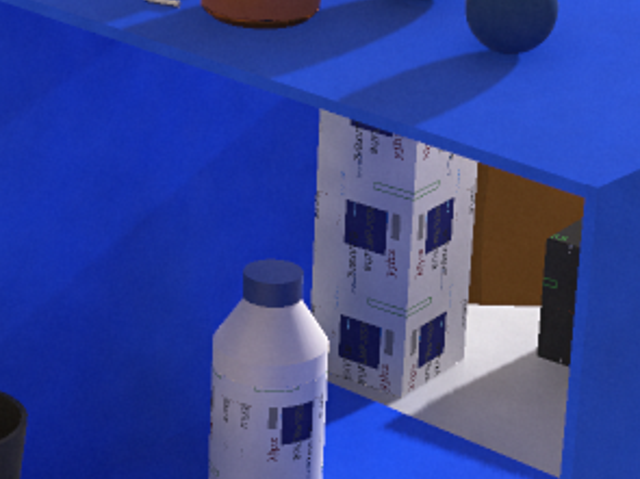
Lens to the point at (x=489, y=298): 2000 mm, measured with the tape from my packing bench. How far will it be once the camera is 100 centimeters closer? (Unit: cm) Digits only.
100
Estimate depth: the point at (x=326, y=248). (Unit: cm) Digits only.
148.7
